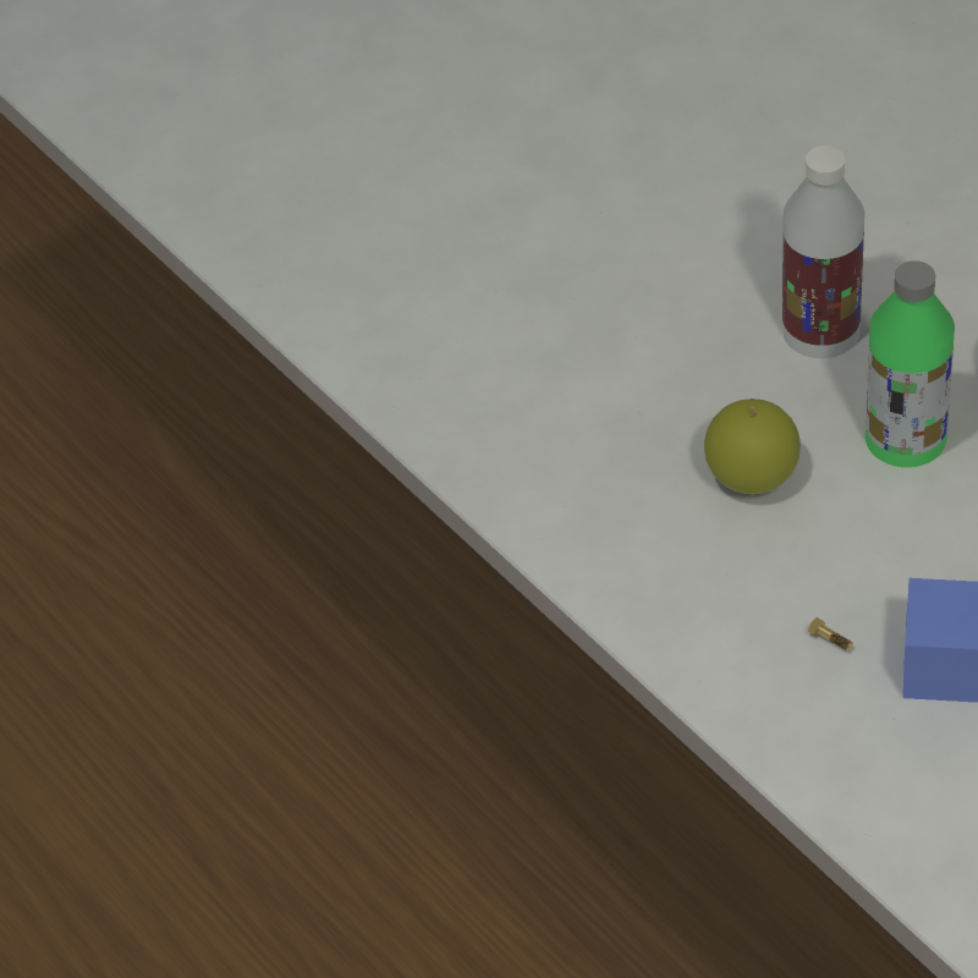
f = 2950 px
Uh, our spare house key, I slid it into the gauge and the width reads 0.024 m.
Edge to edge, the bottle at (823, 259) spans 0.06 m.
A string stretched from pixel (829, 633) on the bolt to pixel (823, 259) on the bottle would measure 0.3 m.
